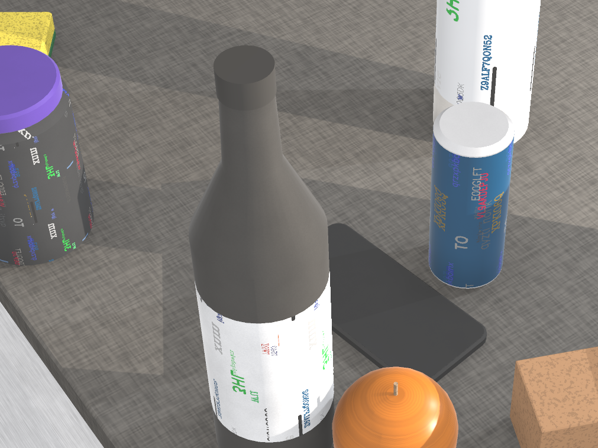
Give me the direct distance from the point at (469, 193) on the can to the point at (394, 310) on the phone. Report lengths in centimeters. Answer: 10.4 centimeters.
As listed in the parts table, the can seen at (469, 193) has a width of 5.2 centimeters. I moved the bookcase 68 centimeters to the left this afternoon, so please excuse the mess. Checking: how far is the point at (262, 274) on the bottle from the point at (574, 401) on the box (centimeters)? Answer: 22.2 centimeters.
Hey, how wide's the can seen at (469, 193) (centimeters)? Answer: 5.2 centimeters.
